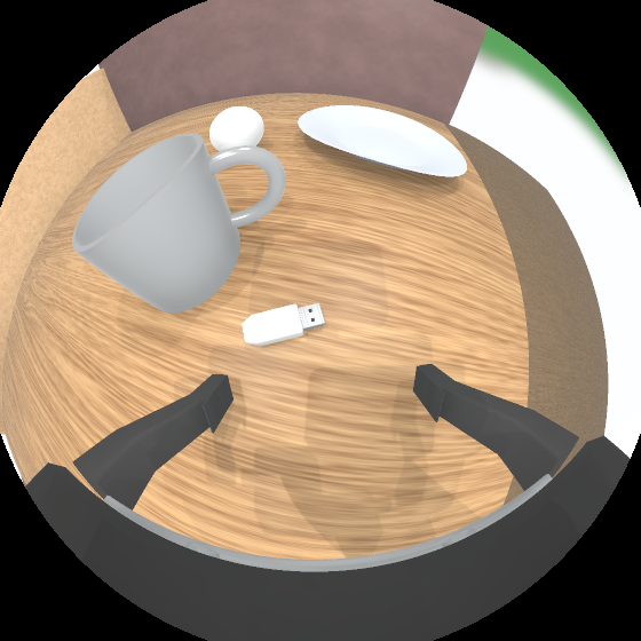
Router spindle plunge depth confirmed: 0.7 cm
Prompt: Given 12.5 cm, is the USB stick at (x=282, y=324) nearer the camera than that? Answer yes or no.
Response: yes

